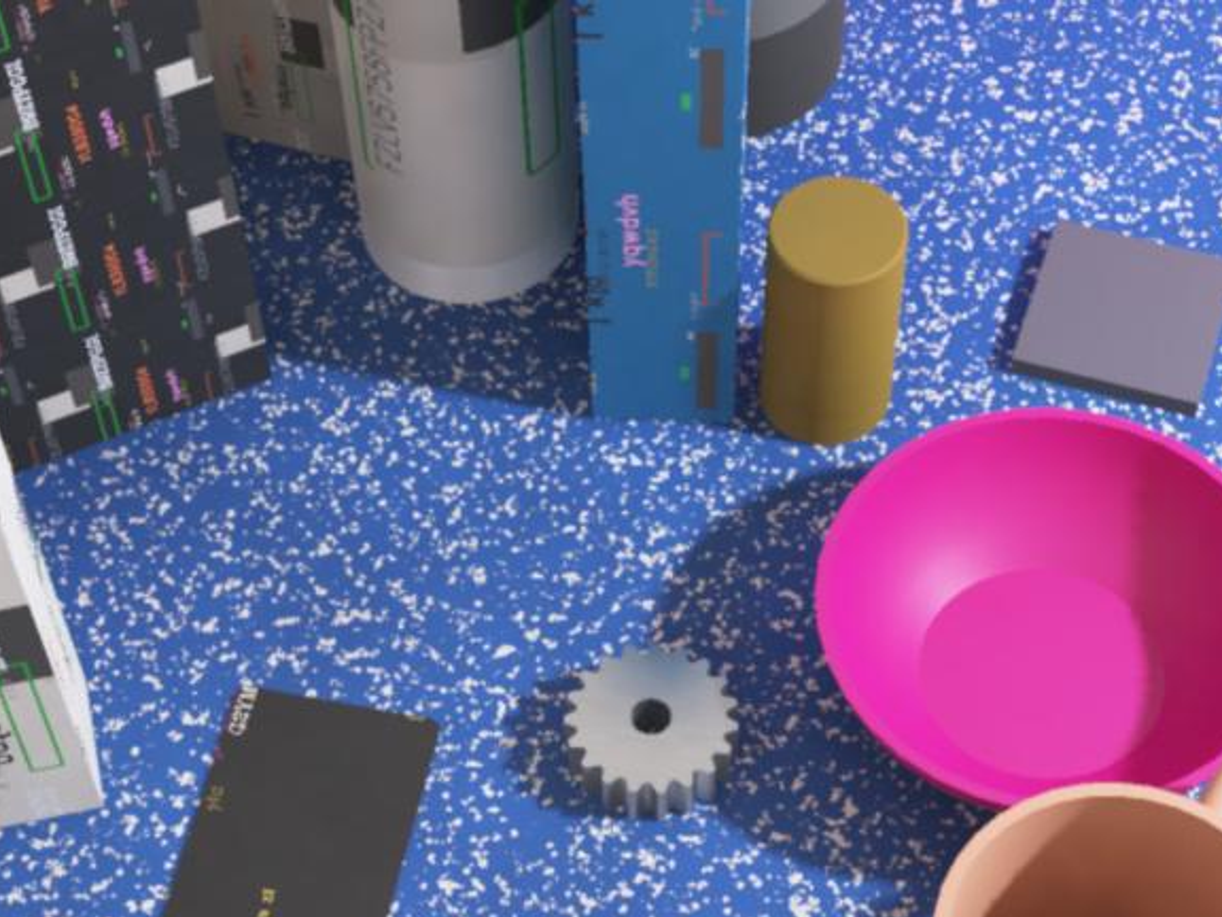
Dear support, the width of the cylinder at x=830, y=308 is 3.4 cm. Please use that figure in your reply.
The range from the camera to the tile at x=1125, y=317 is 76 cm.
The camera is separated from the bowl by 71.6 cm.
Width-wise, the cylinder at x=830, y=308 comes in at 3.4 cm.
